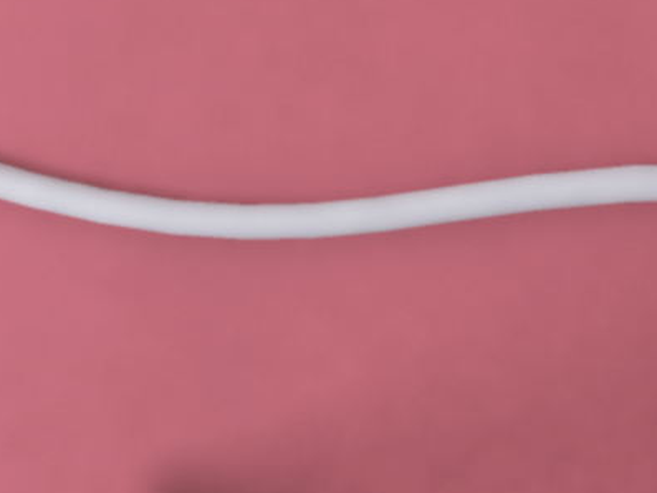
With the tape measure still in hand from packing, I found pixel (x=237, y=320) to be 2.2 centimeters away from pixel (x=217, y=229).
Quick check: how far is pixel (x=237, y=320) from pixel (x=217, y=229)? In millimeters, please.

22 millimetres

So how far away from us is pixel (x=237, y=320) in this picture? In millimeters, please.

About 188 millimetres

